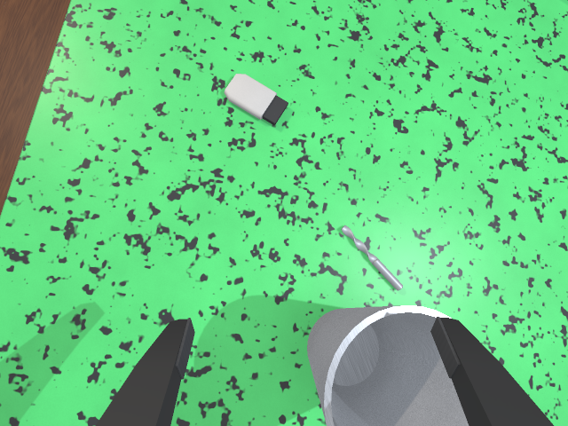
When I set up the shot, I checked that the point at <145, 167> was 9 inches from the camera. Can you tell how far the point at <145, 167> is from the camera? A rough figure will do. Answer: 9 inches from the camera.
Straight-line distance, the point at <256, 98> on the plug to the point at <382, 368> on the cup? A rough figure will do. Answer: 8 inches
